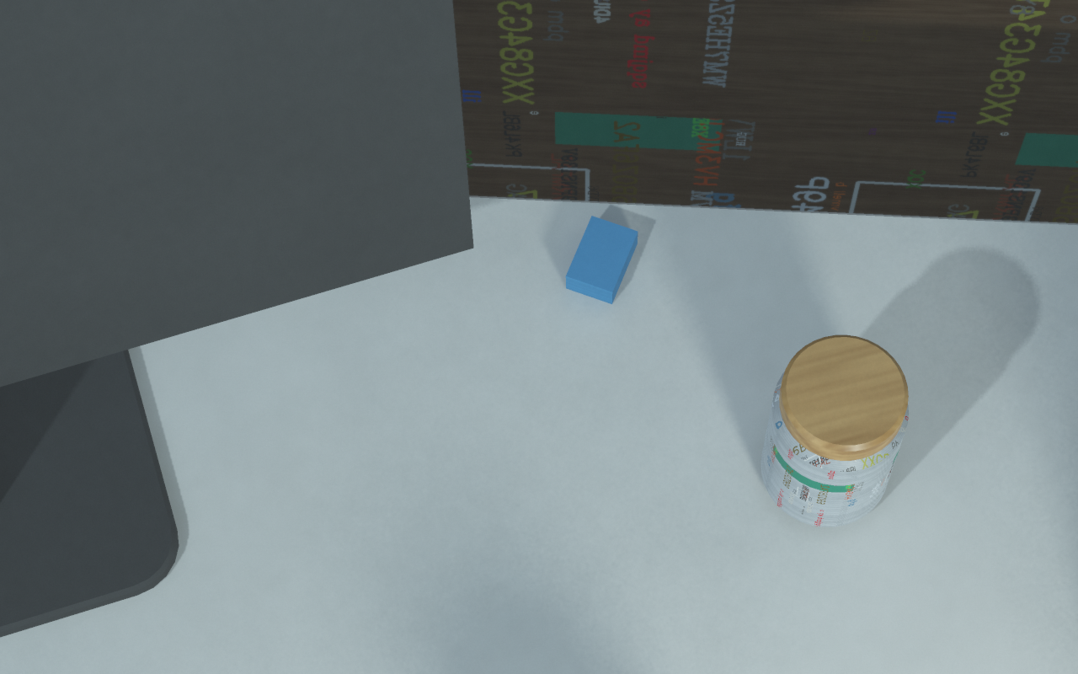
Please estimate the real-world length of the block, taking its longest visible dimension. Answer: I make the block about 1.5 inches.
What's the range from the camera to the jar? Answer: That's 39.8 inches.
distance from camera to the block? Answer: It's roughly 44.8 inches from the lens.
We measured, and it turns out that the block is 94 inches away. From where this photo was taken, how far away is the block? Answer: Depth: 94 inches.
